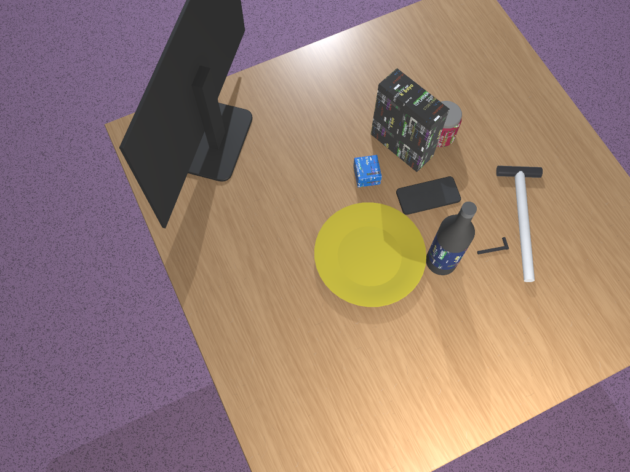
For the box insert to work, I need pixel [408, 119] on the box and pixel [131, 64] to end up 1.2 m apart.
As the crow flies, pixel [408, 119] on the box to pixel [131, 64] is 1.58 m.
